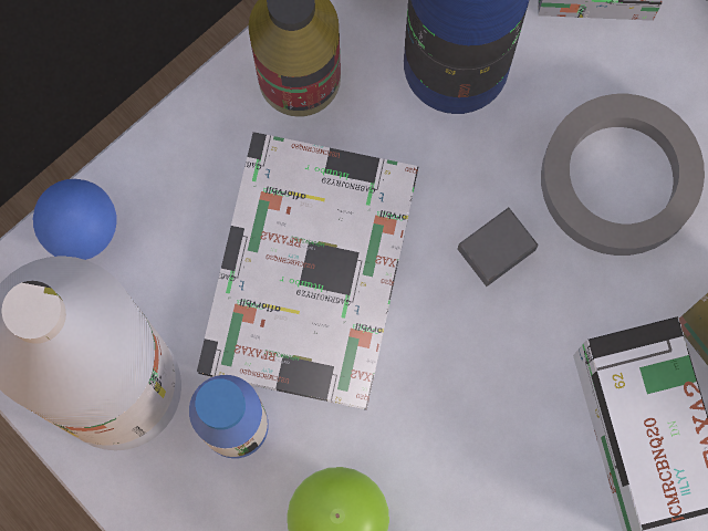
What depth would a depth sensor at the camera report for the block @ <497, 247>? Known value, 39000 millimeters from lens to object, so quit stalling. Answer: That 39000 millimeters doesn't fit this picture. I'd estimate 1156 millimeters.
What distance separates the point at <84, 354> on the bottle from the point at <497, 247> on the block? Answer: The distance is about 360 millimeters.
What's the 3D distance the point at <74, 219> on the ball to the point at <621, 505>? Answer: Around 411 millimeters, point to point.
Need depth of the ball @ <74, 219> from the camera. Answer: I'd estimate 1125 millimeters.
